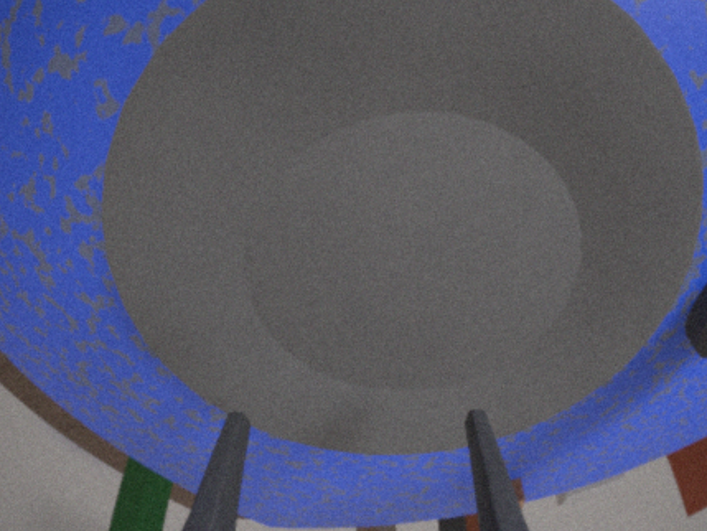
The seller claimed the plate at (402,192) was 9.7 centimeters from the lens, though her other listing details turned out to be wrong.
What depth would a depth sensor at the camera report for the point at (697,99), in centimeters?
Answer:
About 7.7 centimeters from the camera.
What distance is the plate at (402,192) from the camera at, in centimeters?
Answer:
Estimated at 11.4 centimeters.
